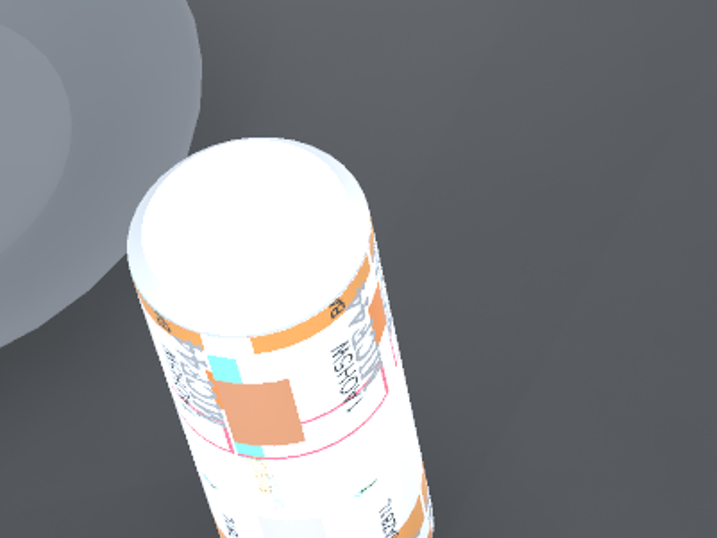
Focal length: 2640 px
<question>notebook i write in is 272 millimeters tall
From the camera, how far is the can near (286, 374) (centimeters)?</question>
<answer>56.6</answer>
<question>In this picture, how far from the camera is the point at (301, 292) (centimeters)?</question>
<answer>55.2</answer>
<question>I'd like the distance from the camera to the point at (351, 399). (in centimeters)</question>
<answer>58.4</answer>
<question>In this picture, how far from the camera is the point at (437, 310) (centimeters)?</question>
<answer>70.9</answer>
